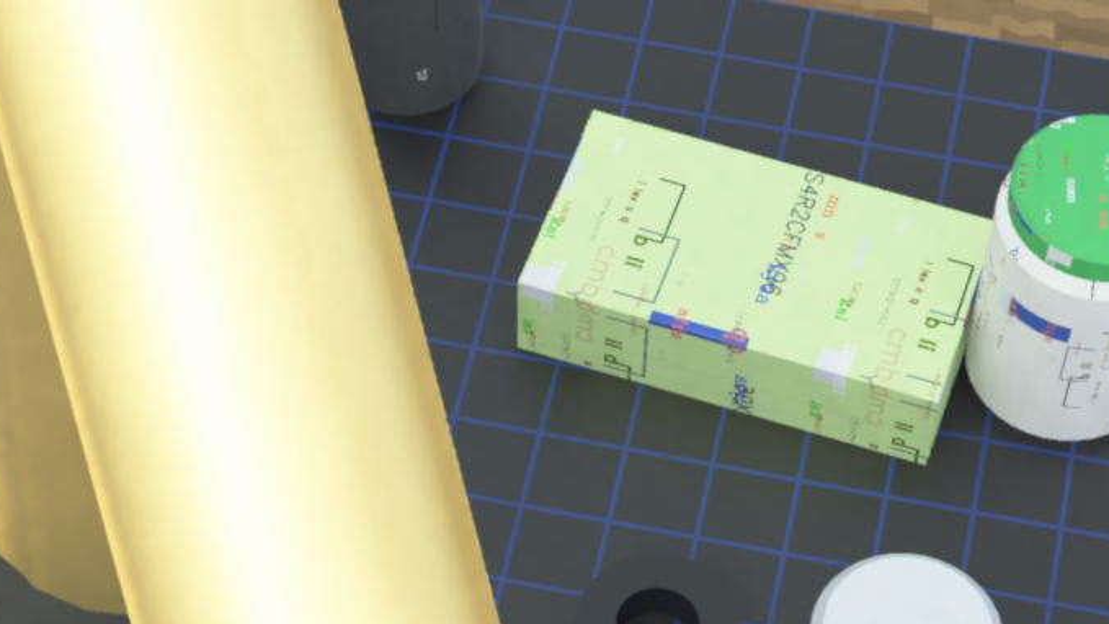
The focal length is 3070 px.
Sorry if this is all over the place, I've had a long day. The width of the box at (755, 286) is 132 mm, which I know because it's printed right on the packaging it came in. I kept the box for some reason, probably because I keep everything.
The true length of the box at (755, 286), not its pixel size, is 223 mm.
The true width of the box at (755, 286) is 132 mm.
